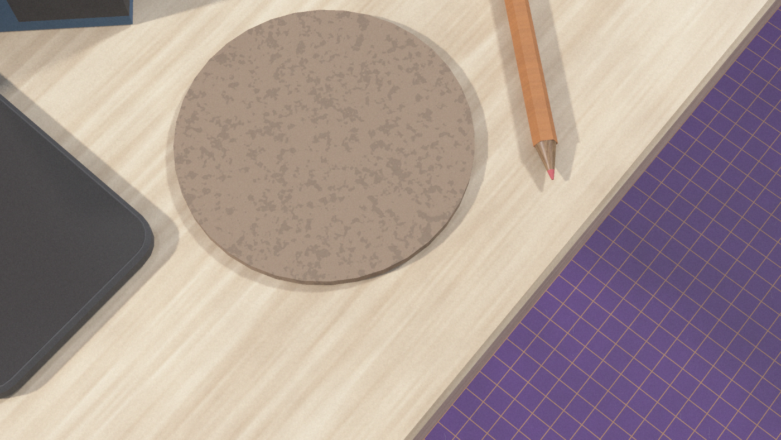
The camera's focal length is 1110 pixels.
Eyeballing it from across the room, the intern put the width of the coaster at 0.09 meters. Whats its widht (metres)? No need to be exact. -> 0.1 meters
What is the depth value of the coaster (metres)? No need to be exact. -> 0.38 meters
